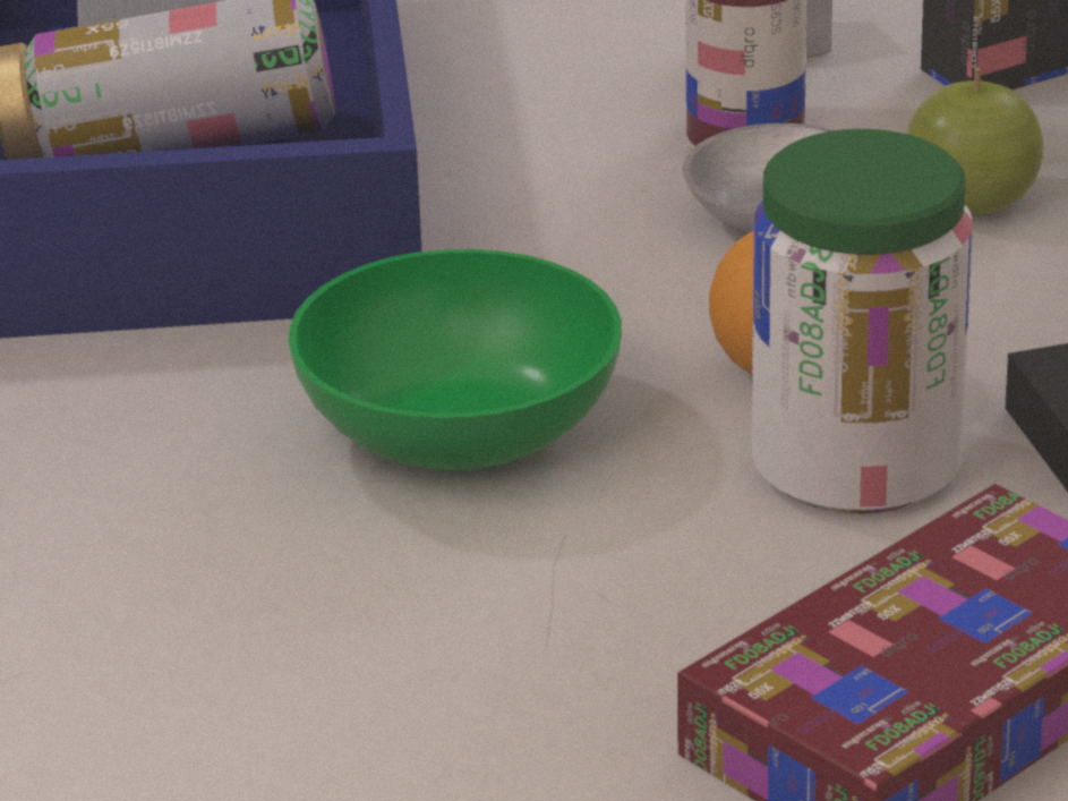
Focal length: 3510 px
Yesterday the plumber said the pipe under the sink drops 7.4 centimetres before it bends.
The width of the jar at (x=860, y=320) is 7.9 centimetres.
